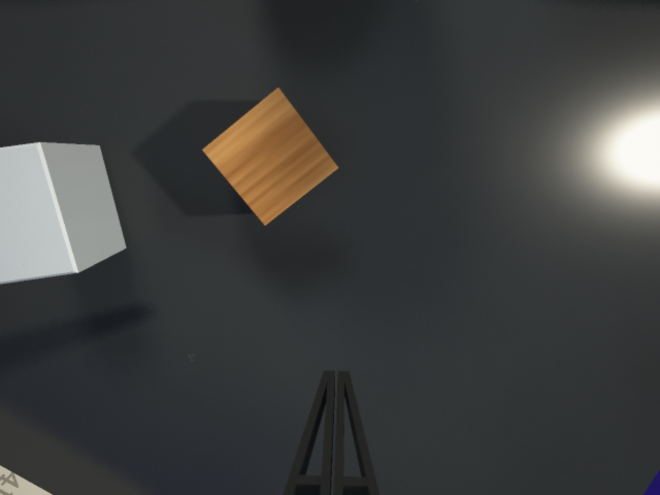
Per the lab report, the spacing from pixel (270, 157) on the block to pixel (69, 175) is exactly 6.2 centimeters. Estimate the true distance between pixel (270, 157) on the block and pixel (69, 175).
6.2 centimeters

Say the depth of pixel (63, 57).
about 13.7 centimeters

